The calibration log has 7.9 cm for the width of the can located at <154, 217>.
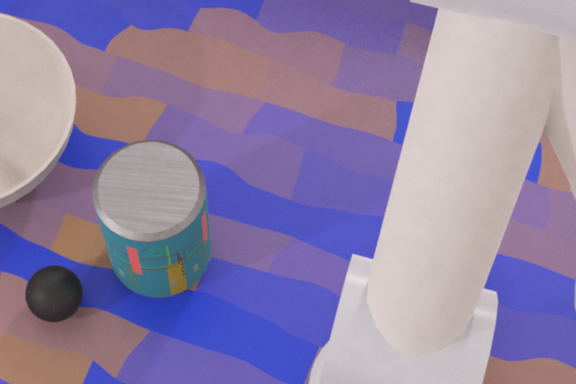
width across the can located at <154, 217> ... 7.9 cm
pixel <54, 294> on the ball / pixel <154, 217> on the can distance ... 11.7 cm
